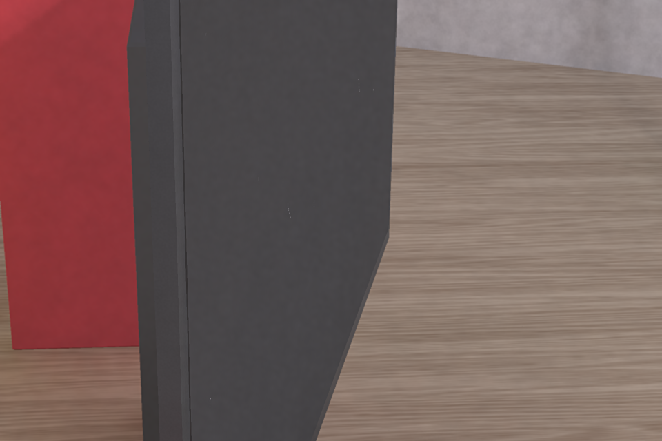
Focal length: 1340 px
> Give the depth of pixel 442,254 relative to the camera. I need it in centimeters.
roughly 282.8cm
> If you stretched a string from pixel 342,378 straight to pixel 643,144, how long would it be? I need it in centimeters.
roughly 150.8cm
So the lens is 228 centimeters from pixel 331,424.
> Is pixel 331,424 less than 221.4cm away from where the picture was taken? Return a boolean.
false
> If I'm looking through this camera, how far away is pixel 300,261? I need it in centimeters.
roughly 66.9cm
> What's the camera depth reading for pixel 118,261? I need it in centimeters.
roughly 245.7cm
